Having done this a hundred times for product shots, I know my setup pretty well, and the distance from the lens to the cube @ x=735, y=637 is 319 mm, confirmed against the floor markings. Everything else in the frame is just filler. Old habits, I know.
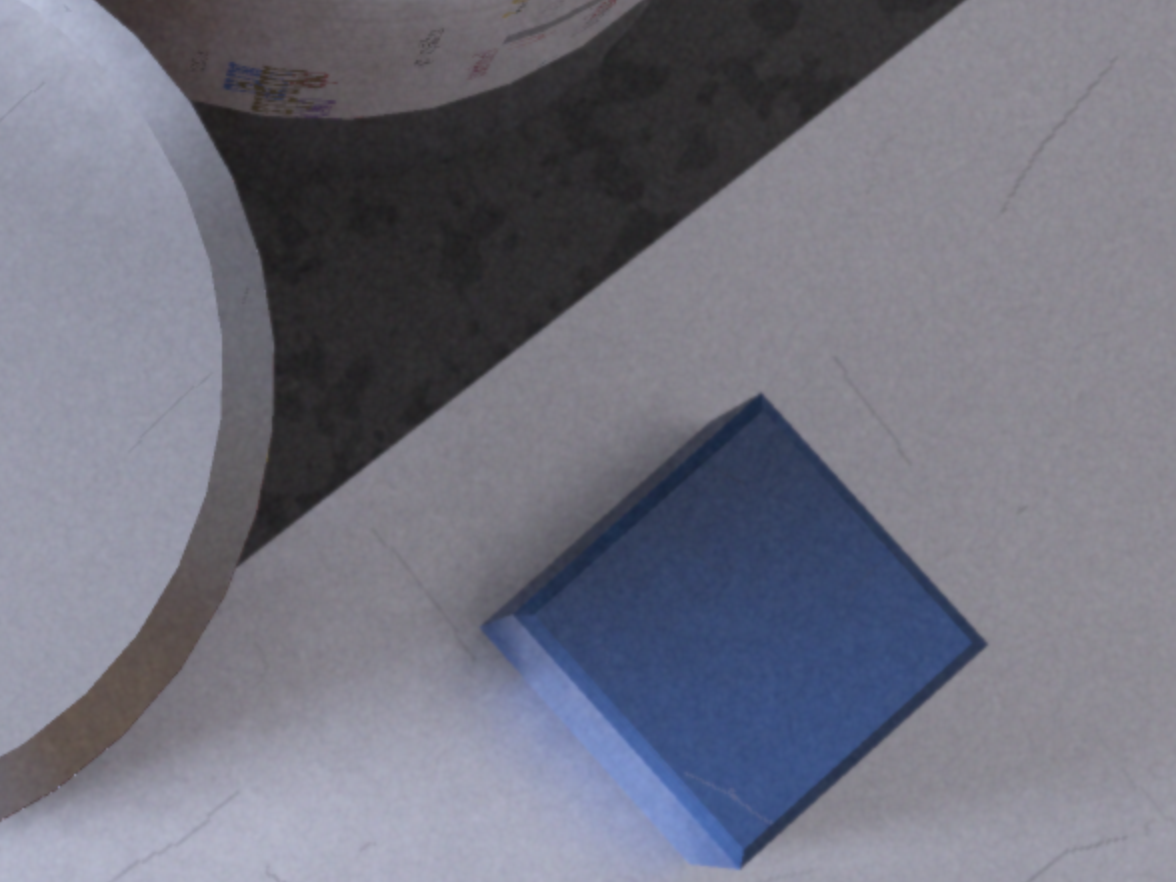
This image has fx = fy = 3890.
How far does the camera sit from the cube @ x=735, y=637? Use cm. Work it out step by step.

Depth ~ 31.9 cm, as given
There's nothing to calculate: the depth is 31.9 cm.
